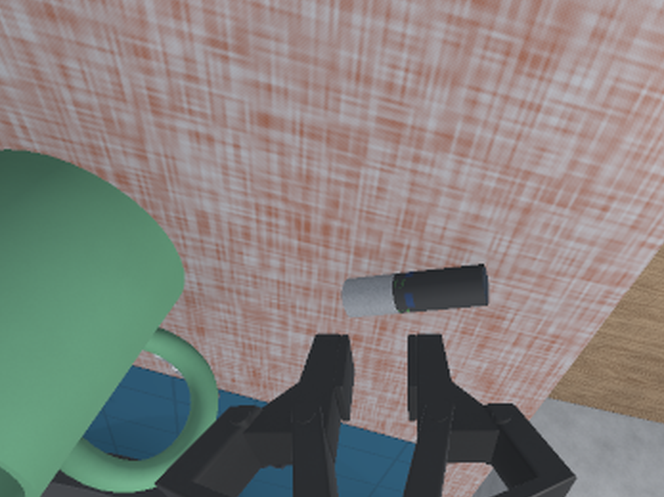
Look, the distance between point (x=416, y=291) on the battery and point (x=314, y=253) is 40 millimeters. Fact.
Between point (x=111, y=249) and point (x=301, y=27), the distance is 91 millimeters.
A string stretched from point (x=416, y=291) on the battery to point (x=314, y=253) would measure 40 millimeters.
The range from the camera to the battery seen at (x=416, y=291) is 151 millimeters.
